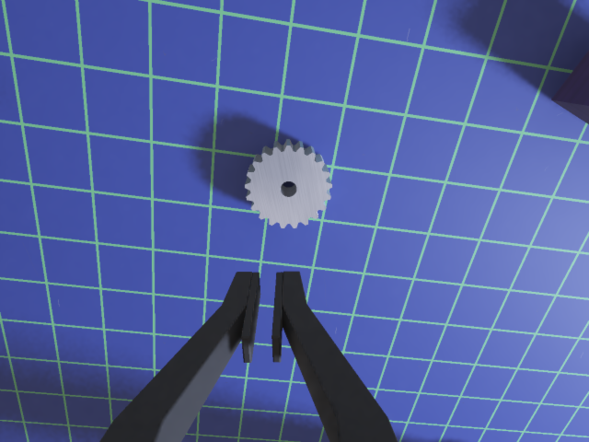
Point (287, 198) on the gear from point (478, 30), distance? 11.8 centimetres
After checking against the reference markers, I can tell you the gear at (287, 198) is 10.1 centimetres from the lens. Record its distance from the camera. 10.1 centimetres
